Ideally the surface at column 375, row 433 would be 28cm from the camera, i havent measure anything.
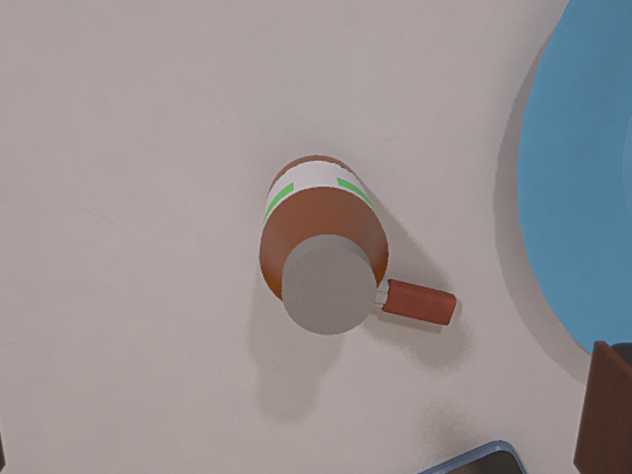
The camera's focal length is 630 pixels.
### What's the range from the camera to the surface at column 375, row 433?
34.2cm

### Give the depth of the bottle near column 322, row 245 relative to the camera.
19.4cm

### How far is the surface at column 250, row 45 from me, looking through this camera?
27.9cm

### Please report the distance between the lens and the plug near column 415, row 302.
30.7cm

